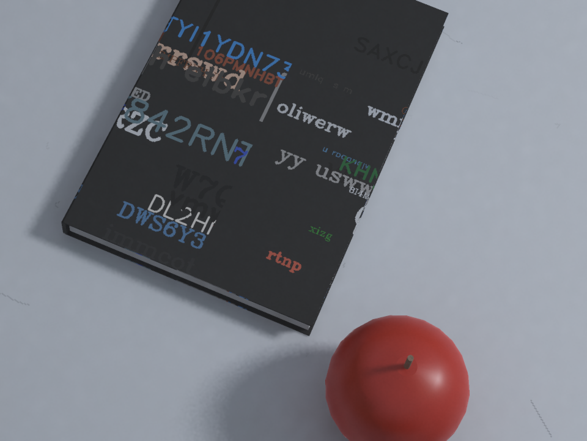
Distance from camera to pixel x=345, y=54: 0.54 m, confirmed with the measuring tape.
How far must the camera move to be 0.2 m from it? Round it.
0.34 m

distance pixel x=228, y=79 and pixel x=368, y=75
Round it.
about 0.05 m

